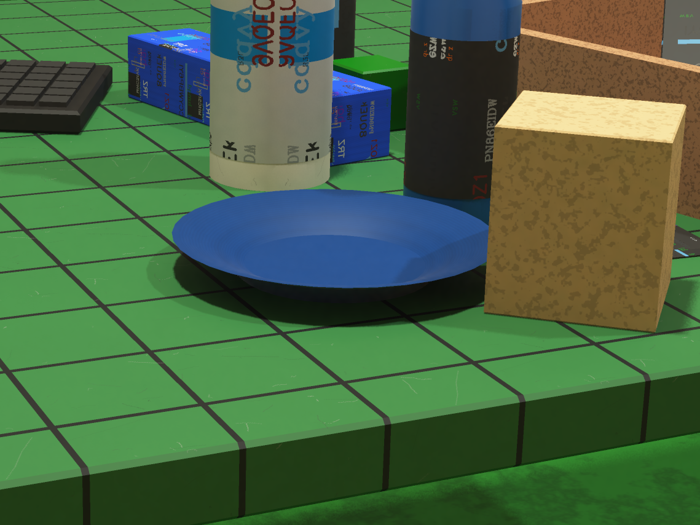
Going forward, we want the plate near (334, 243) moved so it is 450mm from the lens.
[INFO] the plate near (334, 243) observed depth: 851mm
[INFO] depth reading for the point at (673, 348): 743mm
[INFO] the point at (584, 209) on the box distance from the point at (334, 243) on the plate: 146mm
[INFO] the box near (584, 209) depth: 751mm
